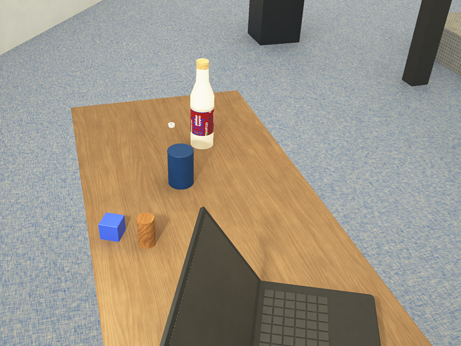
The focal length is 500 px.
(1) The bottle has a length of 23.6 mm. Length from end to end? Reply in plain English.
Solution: I think there's been a mix-up: it looks like 23.6 centimeters, not 23.6 mm.
